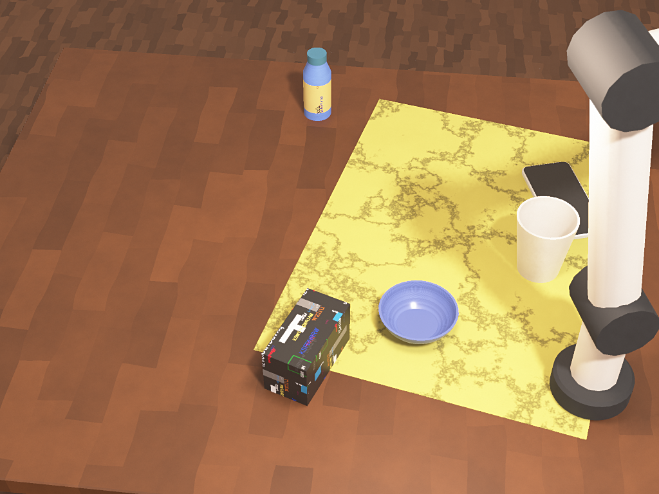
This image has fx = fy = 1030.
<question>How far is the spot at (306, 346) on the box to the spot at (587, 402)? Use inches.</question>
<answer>13.3 inches</answer>
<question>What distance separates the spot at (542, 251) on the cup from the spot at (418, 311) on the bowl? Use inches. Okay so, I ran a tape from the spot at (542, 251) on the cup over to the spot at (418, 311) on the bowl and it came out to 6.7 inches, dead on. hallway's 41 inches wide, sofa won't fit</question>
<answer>6.7 inches</answer>
